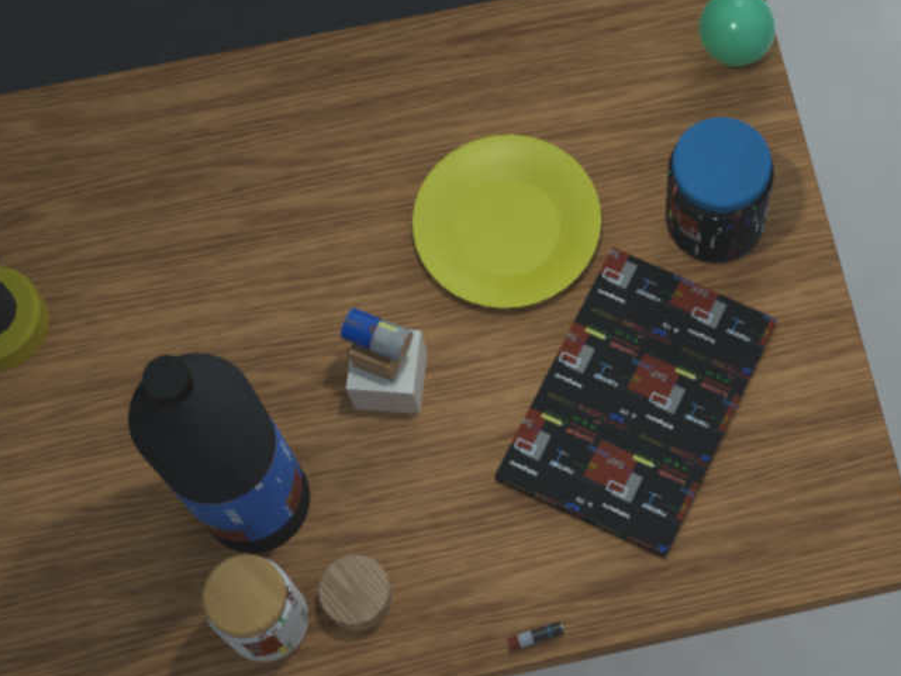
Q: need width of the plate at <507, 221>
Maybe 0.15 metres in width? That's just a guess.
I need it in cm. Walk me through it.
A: Depth ≈ 154.0 cm
Endpoints: (413, 221), (600, 221)
Apparent size = 600 − 413 = 187 px
Focal length ≈ 1820 px
Real size = depth × apparent size ÷ focal length = 154.0 × 187 ÷ 1820 = 15.8 cm
